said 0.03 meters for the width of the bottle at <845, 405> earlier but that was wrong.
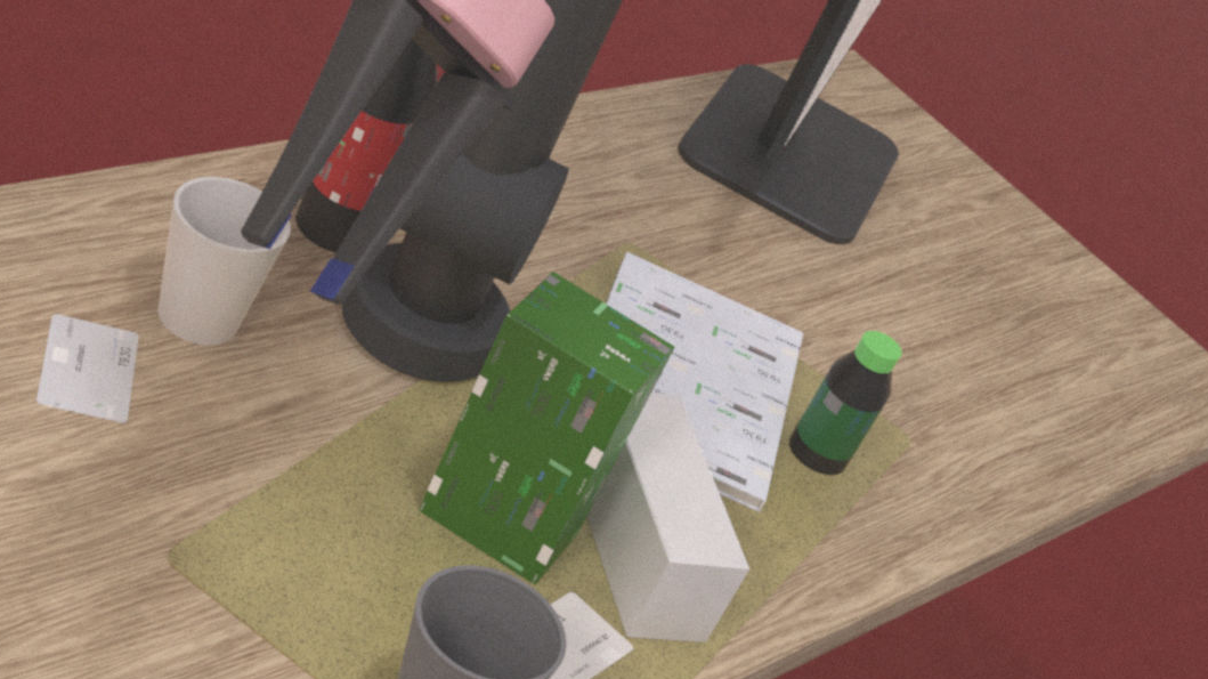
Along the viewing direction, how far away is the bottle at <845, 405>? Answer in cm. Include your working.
Actual span ≈ 4.5 cm
Edges: (821, 385), (875, 418)
Span in pixels = √((875 − 821)² + (418 − 385)²) = 63 px
Focal length ≈ 2040 px
Distance from the camera = focal length × actual span / span in pixels = 2040 × 4.5 / 63 = 145.7 cm
